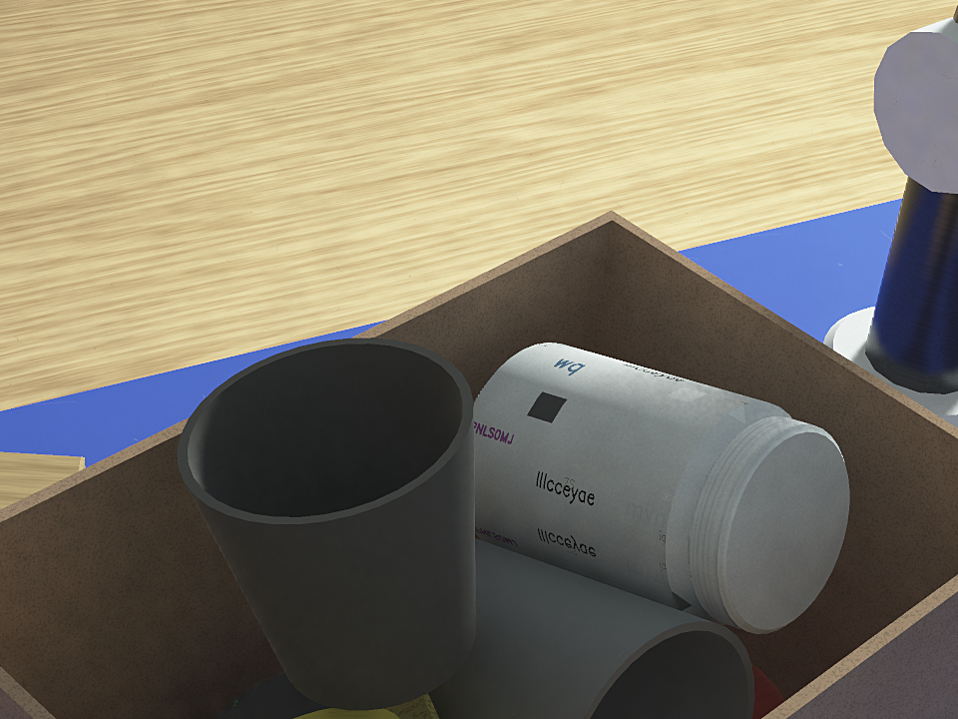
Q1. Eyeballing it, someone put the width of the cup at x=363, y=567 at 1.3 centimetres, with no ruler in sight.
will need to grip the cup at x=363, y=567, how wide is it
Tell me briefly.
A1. Around 7.6 centimetres, I'd say.

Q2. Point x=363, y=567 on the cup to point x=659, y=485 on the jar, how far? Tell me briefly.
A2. Close to 11.6 centimetres.

